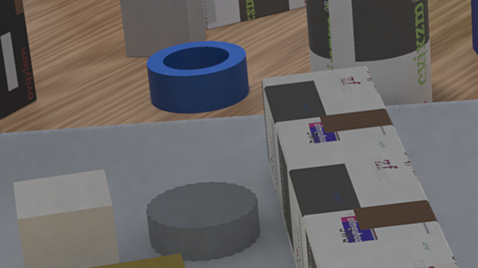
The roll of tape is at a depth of 841 mm.
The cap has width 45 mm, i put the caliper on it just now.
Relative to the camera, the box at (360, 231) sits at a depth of 638 mm.
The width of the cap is 45 mm.
